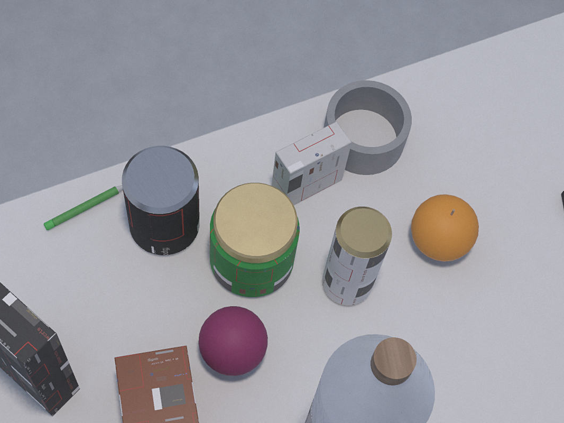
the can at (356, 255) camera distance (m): 0.92
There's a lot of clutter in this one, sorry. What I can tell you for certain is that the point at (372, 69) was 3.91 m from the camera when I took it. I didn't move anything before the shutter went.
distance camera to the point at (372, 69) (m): 3.91
